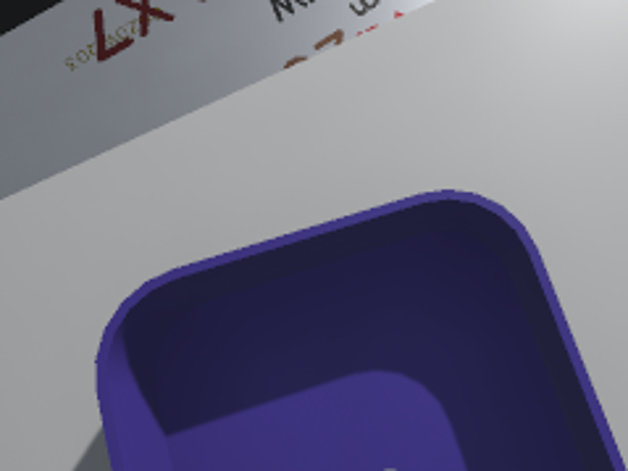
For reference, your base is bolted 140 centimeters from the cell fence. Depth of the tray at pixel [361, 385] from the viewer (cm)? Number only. 18.2
